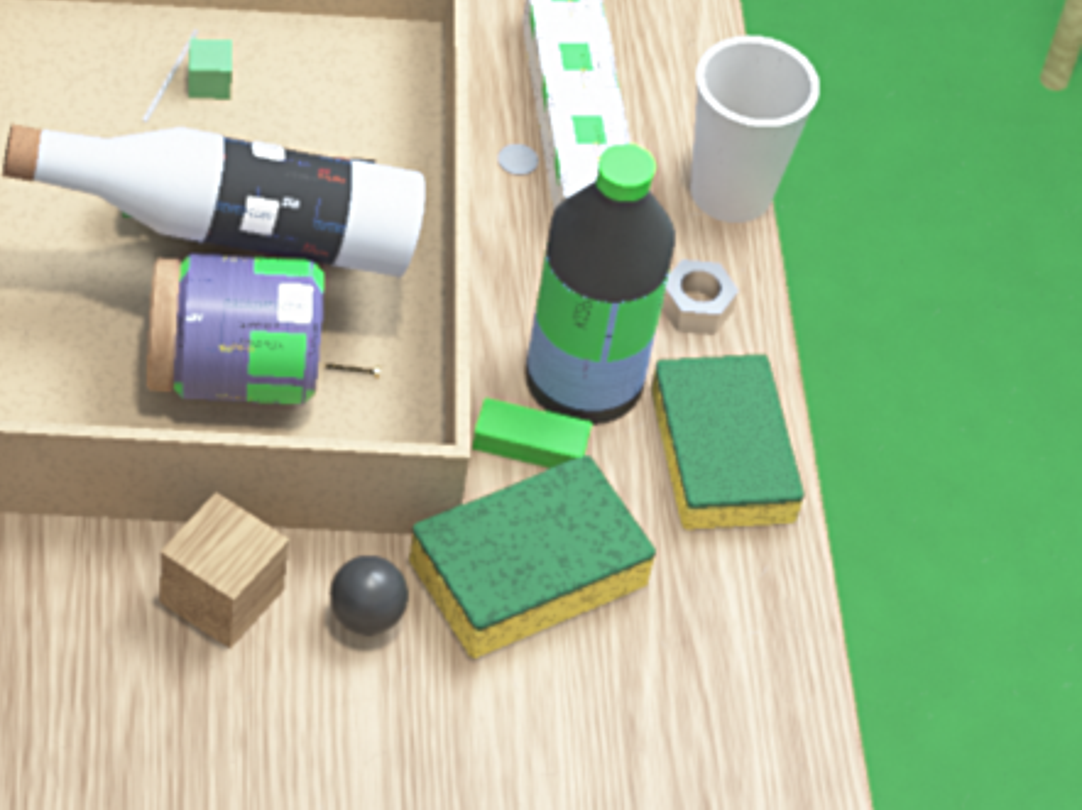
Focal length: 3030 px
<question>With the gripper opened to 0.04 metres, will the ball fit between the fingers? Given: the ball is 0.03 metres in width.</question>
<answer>Yes</answer>
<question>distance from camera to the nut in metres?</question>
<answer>1.29 metres</answer>
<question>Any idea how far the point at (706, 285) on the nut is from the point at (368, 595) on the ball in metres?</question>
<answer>0.23 metres</answer>
